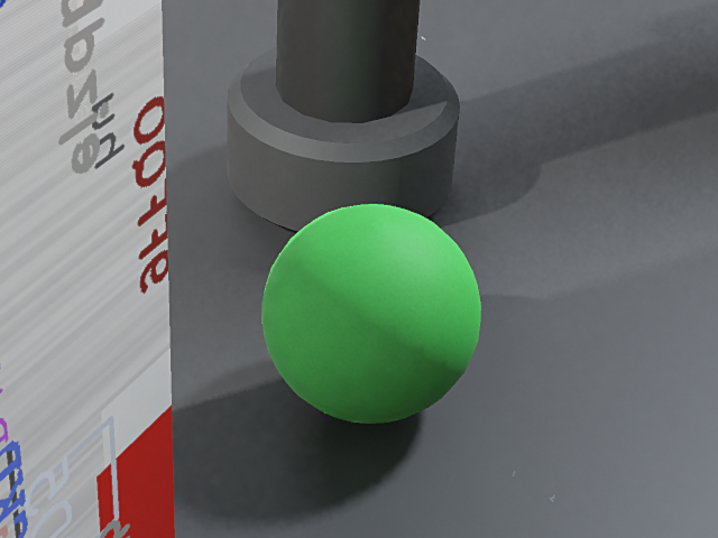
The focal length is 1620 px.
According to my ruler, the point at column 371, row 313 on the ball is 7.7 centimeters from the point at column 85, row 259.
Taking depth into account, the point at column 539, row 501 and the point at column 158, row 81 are 12.4 centimeters apart.
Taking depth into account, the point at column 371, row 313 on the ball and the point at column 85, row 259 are 7.7 centimeters apart.
